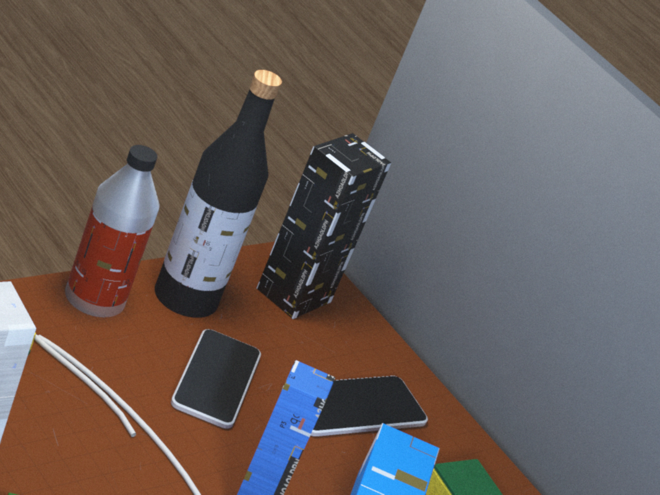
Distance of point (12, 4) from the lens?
3.64 m
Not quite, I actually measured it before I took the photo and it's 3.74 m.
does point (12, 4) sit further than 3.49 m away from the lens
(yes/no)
yes
